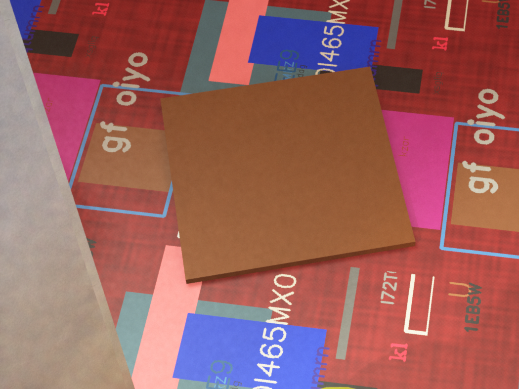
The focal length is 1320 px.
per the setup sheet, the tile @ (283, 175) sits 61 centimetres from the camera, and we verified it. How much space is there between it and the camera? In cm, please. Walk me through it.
Distance from the camera: about 61.0 cm (given)
No estimate is needed, so the answer is 61.0 cm.
